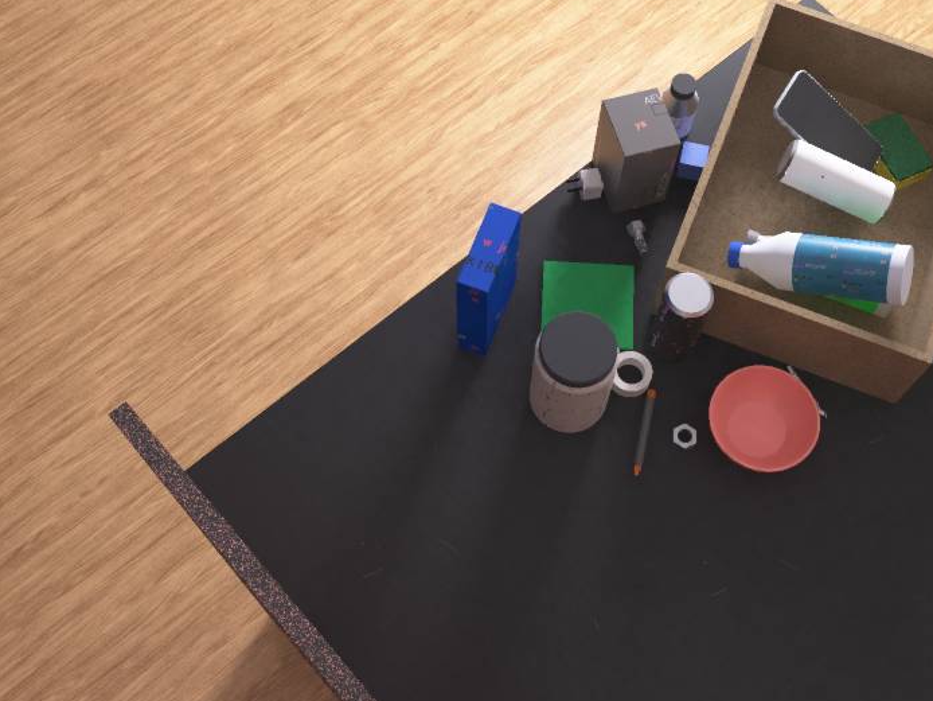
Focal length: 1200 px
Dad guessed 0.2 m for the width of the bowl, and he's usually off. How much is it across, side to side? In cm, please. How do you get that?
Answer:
Distance ≈ 133.6 cm
Edges: (710, 419), (819, 419)
Size in pixels = 819 - 710 = 109 px
Real size = distance · size in pixels / focal length = 133.6 · 109 / 1200 = 12.1 cm
